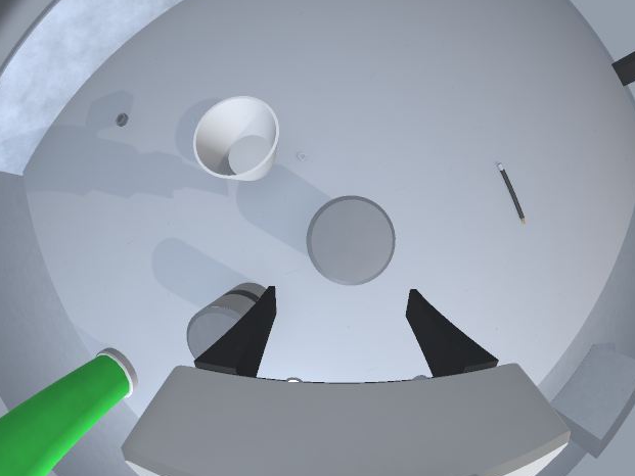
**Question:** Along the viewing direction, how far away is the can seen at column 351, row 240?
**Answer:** It's 7.9 inches away.

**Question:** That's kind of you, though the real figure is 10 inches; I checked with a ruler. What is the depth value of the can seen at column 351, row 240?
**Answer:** Depth: 10 inches.

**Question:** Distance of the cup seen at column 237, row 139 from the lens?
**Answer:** It's 15 inches away.

